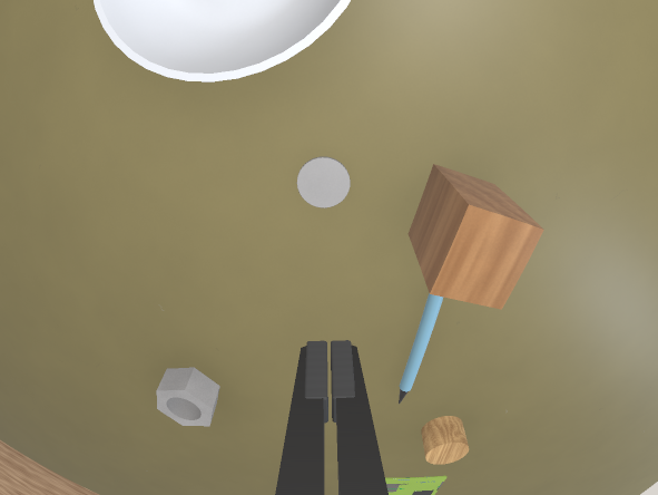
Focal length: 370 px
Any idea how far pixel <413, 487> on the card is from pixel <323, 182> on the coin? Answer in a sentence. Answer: Measured in 3D, the distance from pixel <413, 487> on the card to pixel <323, 182> on the coin is 12 inches.
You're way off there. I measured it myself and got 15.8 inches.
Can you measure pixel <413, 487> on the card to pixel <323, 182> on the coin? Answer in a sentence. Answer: Between pixel <413, 487> on the card and pixel <323, 182> on the coin, the distance is 15.8 inches.
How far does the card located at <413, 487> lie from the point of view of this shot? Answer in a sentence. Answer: The distance between the lens and the card located at <413, 487> is 15.3 inches.
